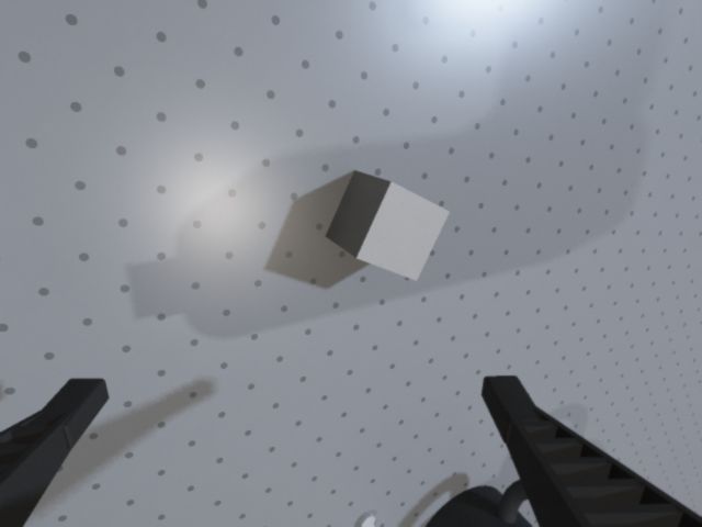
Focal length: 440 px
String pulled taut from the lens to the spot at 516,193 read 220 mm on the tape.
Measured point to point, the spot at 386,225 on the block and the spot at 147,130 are 85 mm apart.
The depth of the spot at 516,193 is 220 mm.
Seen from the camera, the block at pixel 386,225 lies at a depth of 158 mm.
